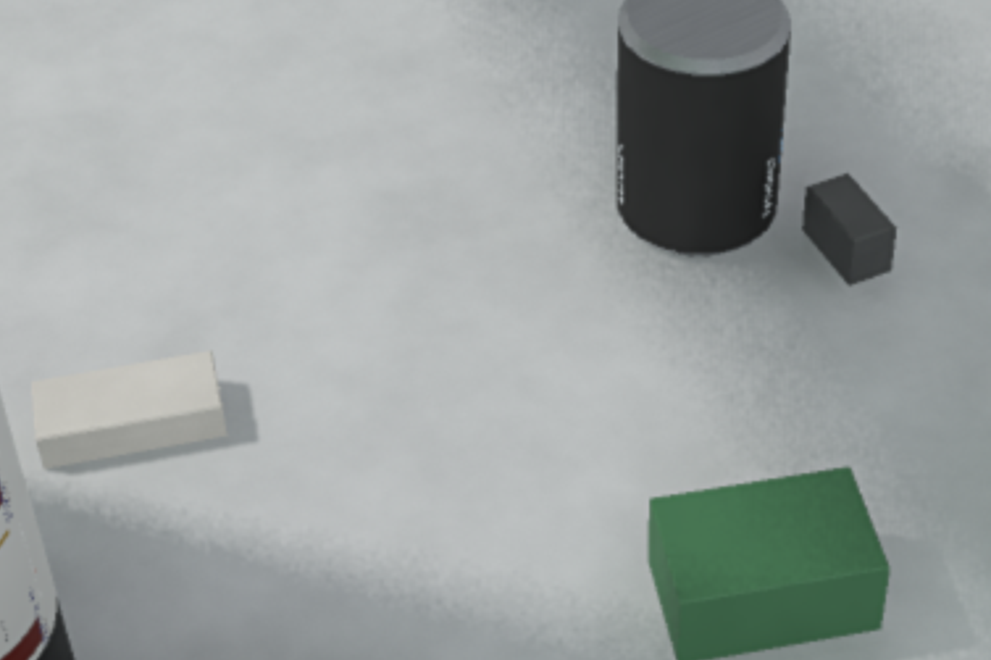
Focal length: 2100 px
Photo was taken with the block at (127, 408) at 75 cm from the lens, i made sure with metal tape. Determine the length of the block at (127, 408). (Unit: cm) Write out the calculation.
Depth = 75.0 cm (given)
Opposite edges: (36, 425), (220, 392)
Apparent span = sqrt((220 - 36)^2 + (425 - 392)^2) = 187 px
Physical span = depth * apparent span / focal length = 75.0 * 187 / 2100 = 6.7 cm
